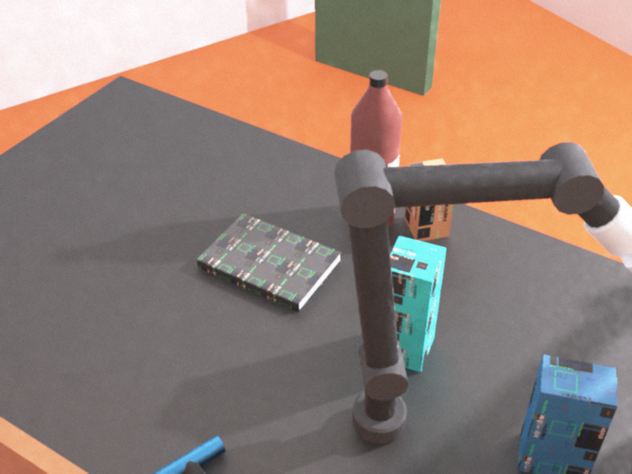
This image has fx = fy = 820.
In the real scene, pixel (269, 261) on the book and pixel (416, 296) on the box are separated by 35 cm, point to point.
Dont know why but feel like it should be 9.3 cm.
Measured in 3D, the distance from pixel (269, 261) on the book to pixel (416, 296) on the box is 35 cm.
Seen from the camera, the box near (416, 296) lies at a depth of 118.1 cm.
